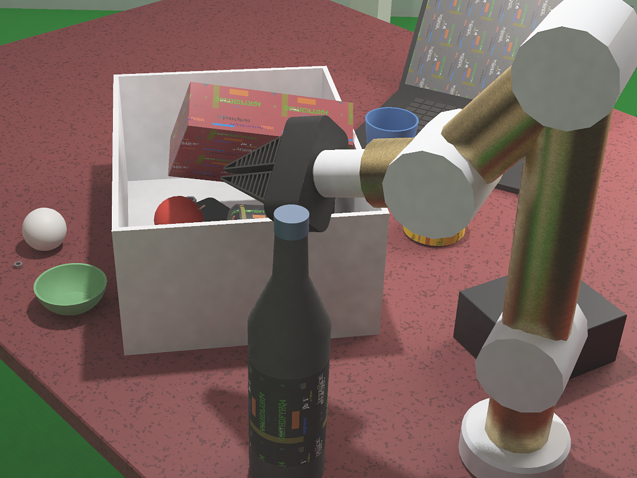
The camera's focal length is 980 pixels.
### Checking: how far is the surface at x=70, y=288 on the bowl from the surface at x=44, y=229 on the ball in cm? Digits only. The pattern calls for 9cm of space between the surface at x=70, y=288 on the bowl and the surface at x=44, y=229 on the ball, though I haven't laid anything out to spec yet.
9.6

